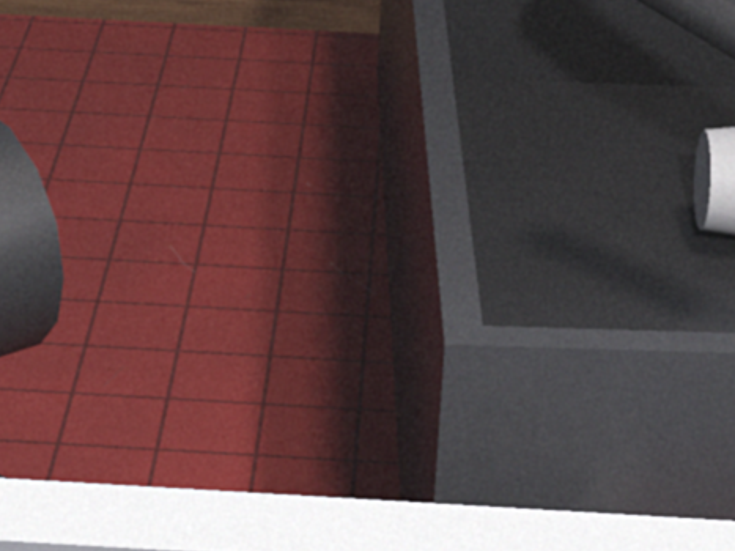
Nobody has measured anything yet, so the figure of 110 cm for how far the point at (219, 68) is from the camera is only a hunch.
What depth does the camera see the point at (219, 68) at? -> 135.7 cm
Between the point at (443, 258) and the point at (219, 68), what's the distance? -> 57.6 cm
